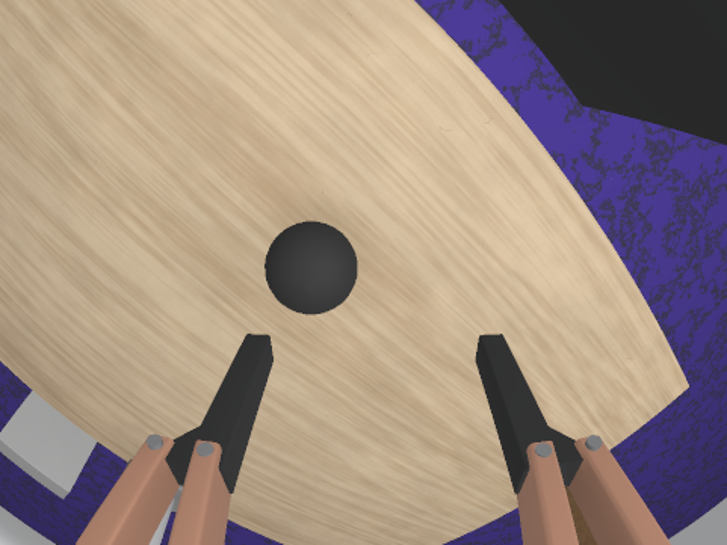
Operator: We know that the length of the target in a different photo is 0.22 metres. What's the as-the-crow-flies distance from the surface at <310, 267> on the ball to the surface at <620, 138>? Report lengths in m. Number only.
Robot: 1.204
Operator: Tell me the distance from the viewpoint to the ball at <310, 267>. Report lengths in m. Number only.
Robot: 0.223
